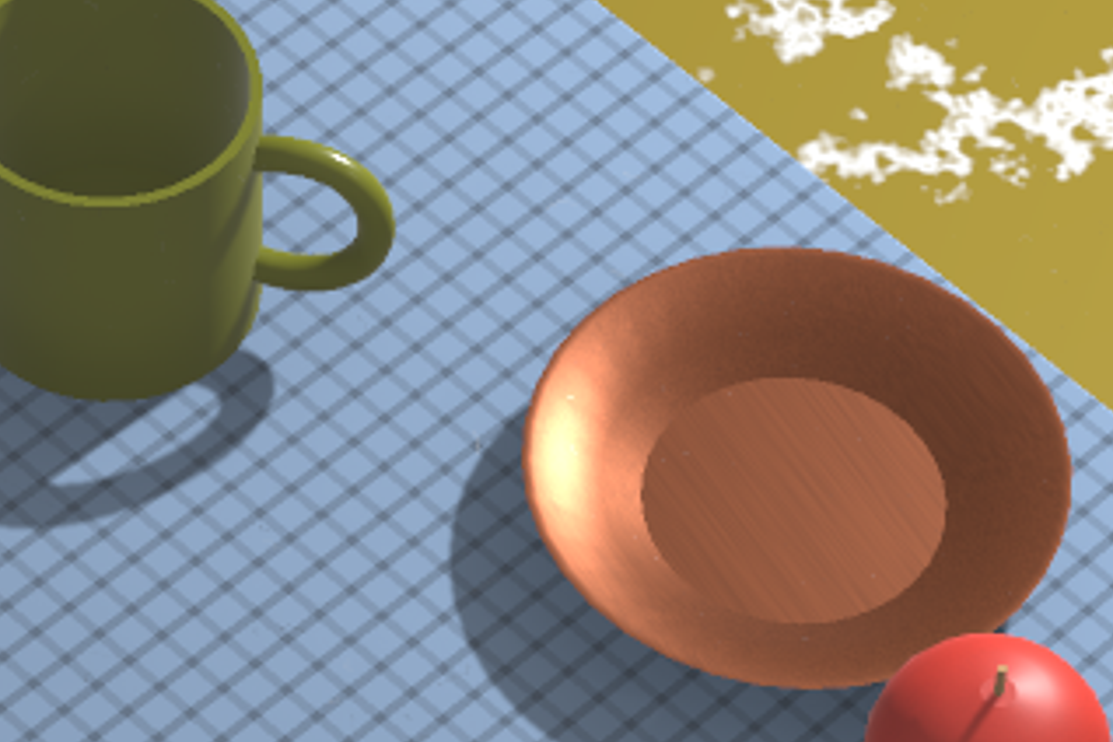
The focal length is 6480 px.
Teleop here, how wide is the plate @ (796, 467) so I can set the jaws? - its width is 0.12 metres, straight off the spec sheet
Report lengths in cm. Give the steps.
True size ≈ 12.0 cm (given)
Answer: 12.0 cm
